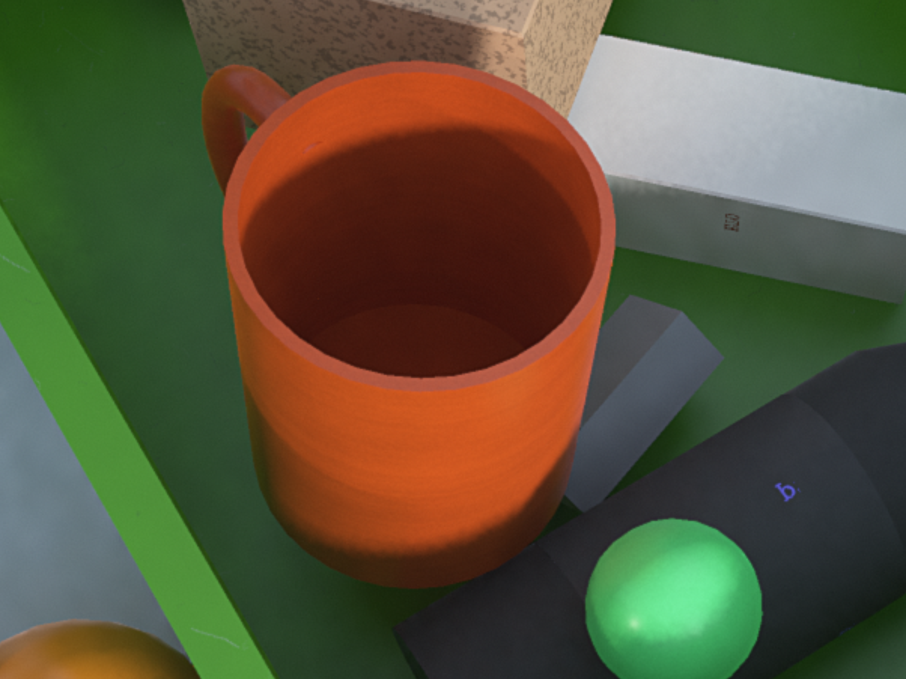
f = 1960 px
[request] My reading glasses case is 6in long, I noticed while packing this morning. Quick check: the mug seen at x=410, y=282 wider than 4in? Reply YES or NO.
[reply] NO
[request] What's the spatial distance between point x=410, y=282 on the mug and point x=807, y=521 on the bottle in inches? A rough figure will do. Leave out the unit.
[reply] 5
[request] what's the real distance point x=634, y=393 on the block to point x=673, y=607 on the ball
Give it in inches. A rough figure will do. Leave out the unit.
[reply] 4
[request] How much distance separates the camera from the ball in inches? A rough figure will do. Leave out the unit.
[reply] 17
